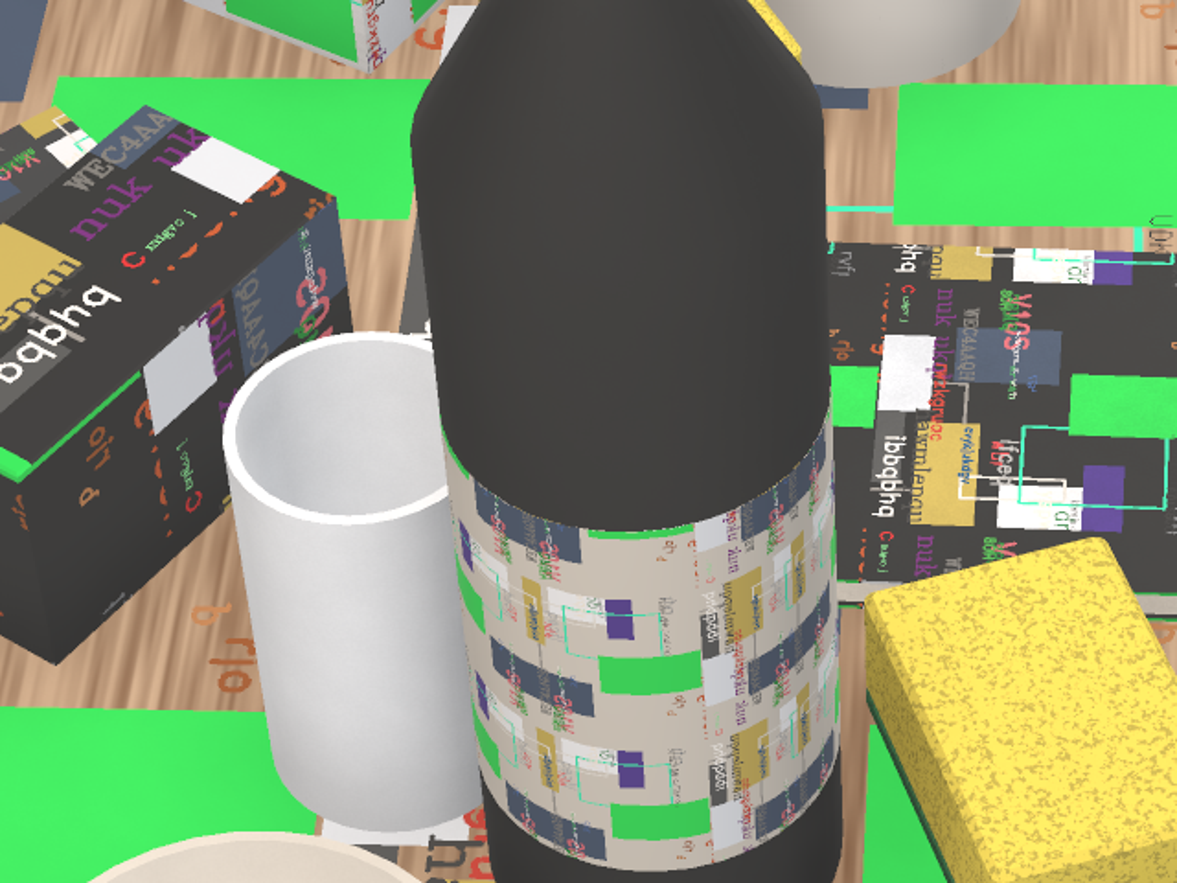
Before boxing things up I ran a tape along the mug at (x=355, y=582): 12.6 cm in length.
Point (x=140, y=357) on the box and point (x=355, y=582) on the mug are 11.8 cm apart.
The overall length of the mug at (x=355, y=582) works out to 12.6 cm.
